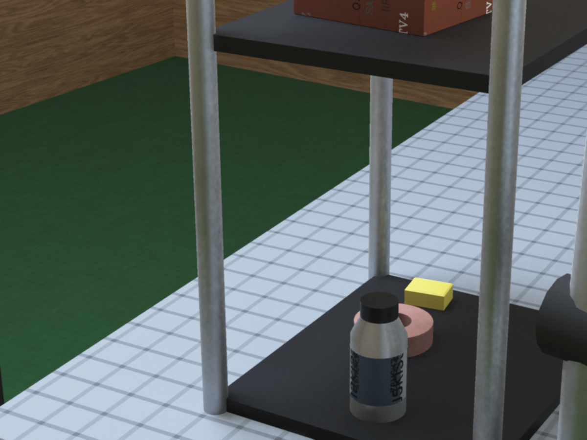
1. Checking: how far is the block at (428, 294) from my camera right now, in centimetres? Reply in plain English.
Relative to the camera, the block at (428, 294) sits at a depth of 122.2cm.
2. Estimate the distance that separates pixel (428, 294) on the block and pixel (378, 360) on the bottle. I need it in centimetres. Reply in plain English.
Going straight from pixel (428, 294) on the block to pixel (378, 360) on the bottle covers 21.4cm.
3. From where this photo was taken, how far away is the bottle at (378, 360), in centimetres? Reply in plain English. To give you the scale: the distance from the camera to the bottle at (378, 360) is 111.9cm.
The z-distance from the camera to the bottle at (378, 360) is 111.9cm.
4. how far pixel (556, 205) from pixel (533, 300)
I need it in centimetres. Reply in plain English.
Measured in 3D, the distance from pixel (556, 205) to pixel (533, 300) is 28cm.
